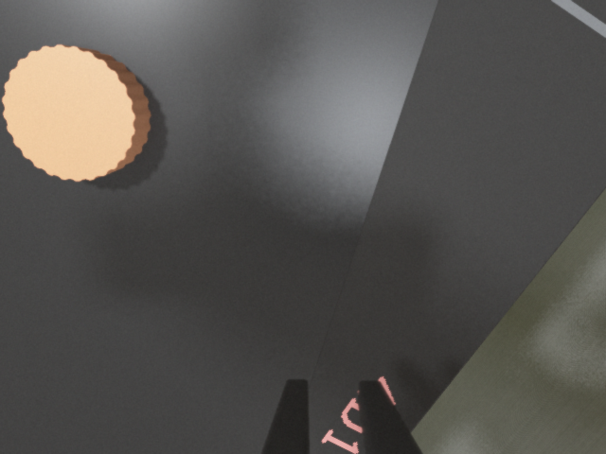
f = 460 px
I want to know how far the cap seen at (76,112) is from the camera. About 0.181 meters.
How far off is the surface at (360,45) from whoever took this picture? Looks like 0.188 meters.
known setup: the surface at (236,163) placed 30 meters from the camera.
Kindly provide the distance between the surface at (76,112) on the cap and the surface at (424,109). Straight line: 0.142 meters.
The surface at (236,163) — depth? It looks closer to 0.203 meters, so I'd double-check that 30 meters.
